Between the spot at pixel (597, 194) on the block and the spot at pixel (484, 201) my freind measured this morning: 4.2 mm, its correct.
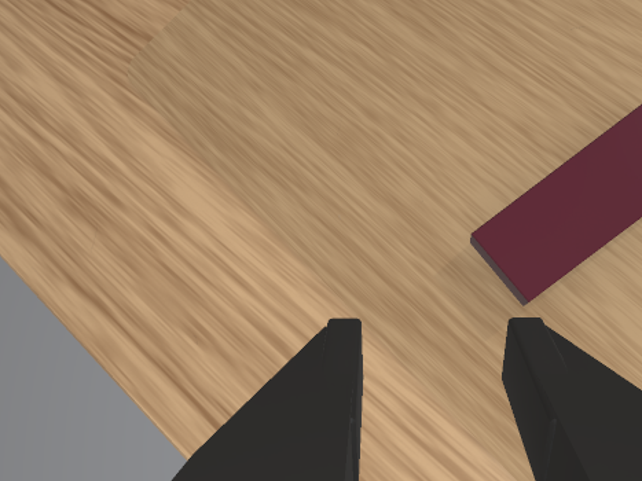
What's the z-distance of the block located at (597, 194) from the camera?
About 16.1 centimetres.
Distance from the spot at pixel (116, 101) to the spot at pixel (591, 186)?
About 22.6 centimetres.
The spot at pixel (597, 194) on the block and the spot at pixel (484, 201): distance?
It looks closer to 4.2 centimetres, so I'd double-check that 4.2 mm.
